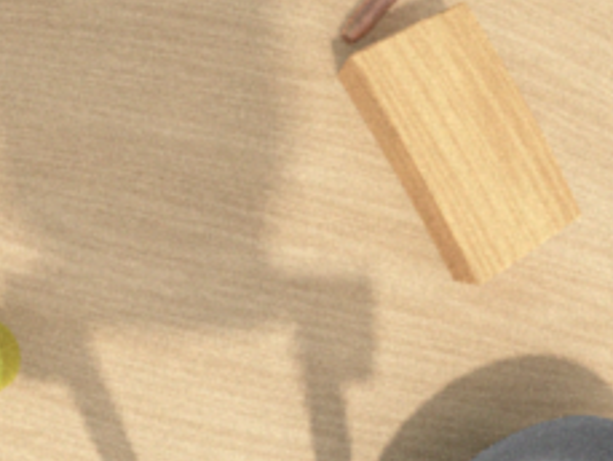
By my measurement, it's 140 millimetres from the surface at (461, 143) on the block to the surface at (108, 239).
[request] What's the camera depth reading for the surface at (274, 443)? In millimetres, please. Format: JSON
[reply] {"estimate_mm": 213}
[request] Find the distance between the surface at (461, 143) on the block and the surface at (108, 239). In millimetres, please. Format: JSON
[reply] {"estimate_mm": 140}
